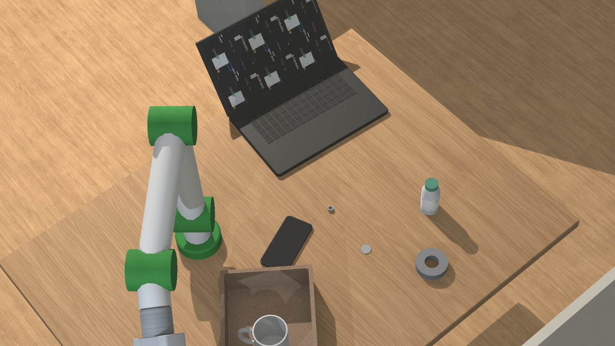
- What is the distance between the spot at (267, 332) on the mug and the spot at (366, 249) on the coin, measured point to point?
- 0.31 m
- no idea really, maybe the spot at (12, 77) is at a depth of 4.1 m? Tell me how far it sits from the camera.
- 3.79 m
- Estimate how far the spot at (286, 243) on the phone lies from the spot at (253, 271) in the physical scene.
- 0.14 m
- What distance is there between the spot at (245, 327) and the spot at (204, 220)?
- 0.26 m
